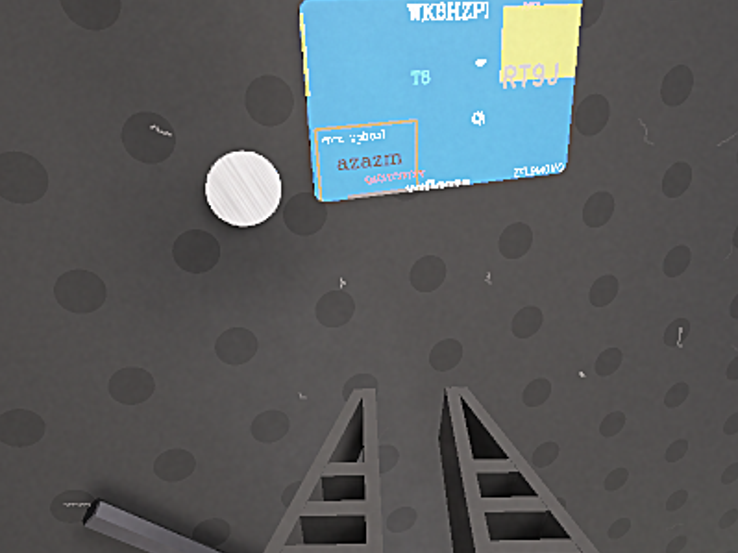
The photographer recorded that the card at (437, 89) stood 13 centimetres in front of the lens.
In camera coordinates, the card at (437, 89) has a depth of 13 centimetres.
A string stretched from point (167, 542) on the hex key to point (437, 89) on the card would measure 13.1 centimetres.
